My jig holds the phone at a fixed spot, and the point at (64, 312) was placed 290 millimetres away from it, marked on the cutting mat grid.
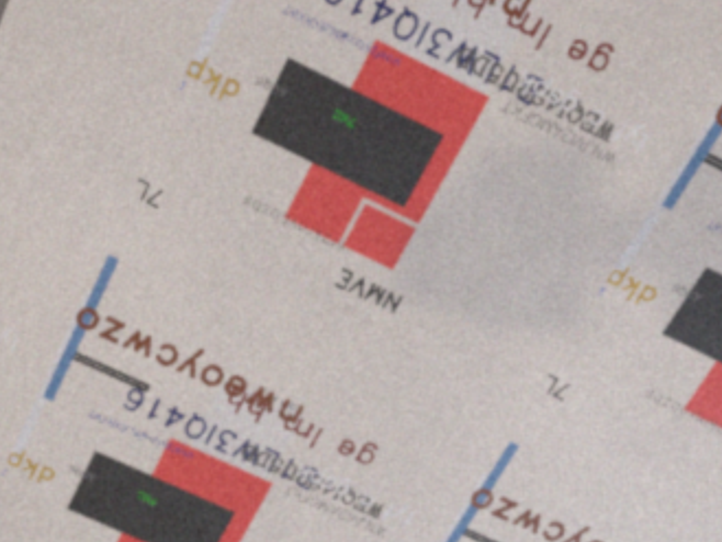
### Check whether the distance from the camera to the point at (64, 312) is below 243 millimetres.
no

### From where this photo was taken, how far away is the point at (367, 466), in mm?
around 310 millimetres

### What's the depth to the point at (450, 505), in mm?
around 316 millimetres

